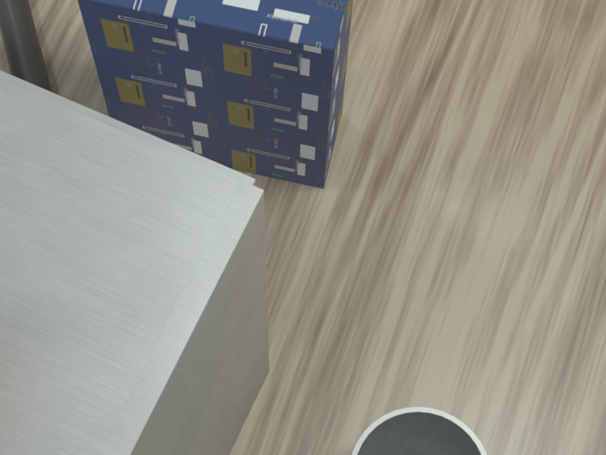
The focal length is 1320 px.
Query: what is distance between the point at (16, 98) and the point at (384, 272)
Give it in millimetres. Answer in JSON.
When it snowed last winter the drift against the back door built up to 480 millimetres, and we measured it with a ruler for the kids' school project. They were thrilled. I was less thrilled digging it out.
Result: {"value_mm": 364}
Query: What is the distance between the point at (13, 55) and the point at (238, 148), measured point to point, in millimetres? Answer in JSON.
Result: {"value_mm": 180}
